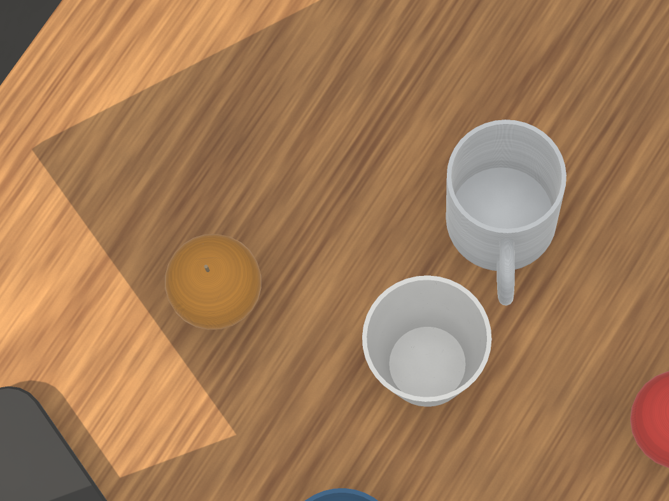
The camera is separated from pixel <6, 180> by 130 cm.
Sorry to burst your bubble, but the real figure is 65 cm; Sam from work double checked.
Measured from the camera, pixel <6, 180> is 65 cm away.
